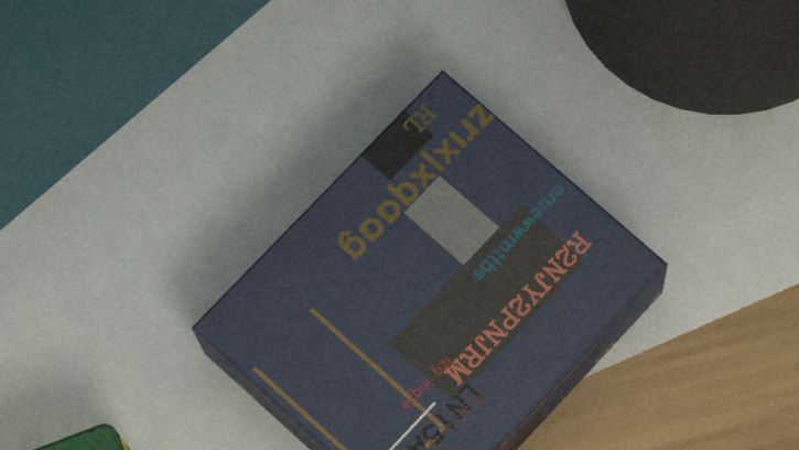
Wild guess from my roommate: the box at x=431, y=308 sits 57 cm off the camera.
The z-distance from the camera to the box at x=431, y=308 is 55.7 cm.
